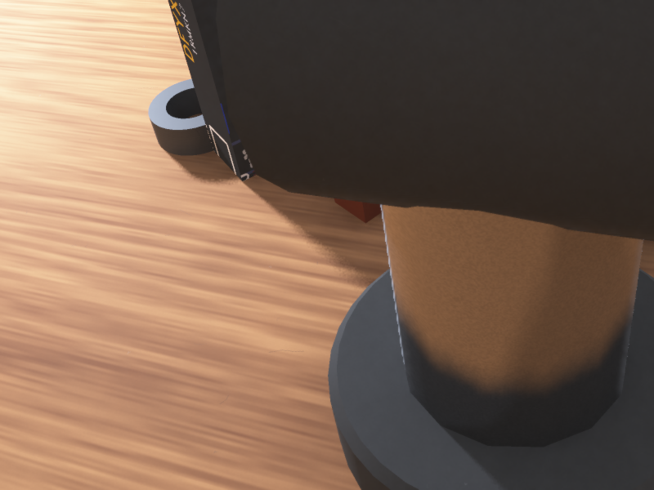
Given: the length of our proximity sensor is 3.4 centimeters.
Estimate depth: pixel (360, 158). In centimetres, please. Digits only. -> 21.4
